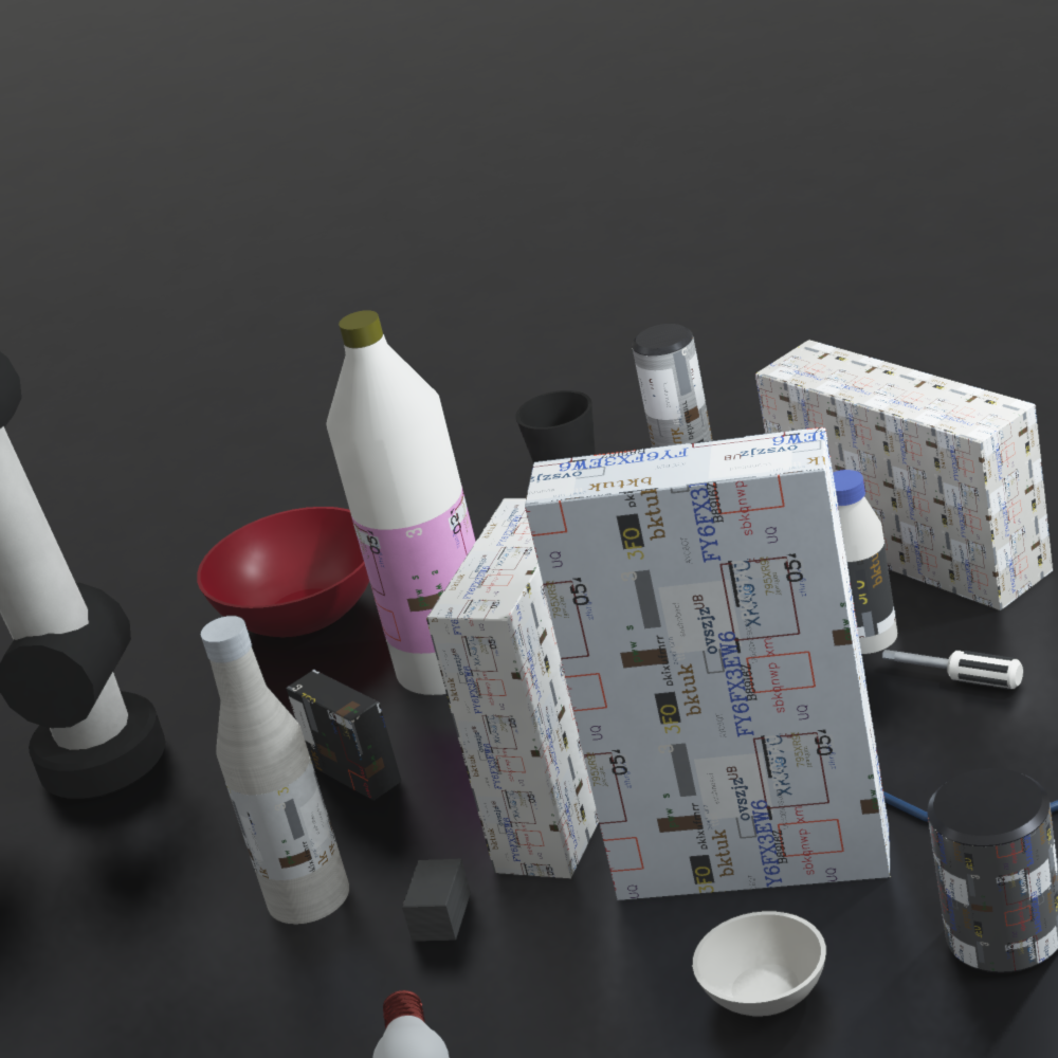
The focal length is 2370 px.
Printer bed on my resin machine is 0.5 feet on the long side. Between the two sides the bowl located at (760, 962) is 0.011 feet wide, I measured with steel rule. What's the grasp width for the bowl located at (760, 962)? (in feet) About 0.3 feet, going by the photo. Is 0.011 feet a typo?
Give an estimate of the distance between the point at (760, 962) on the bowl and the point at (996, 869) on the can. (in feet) 0.6 feet
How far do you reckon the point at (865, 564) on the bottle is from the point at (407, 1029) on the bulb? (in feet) 1.7 feet
